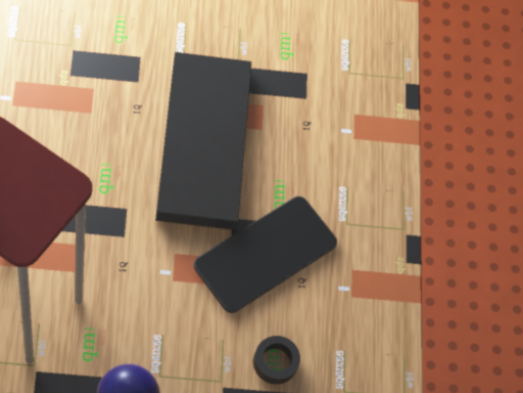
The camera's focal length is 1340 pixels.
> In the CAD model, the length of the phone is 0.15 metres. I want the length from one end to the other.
0.15 metres
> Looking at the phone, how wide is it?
Approx. 0.07 metres
